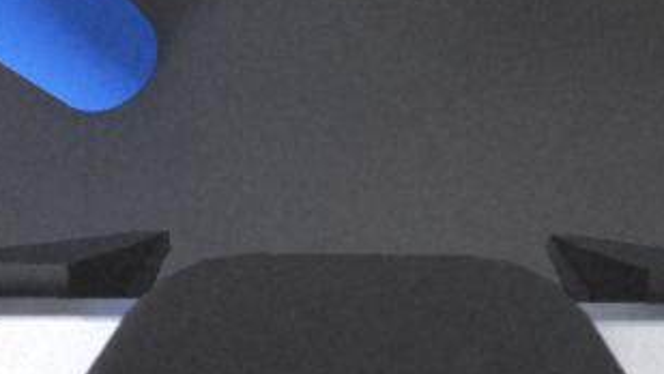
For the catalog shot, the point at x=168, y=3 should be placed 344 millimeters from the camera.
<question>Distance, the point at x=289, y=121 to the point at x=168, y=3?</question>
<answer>69 millimeters</answer>
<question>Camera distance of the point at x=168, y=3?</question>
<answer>255 millimeters</answer>
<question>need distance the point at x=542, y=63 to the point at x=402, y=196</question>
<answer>65 millimeters</answer>
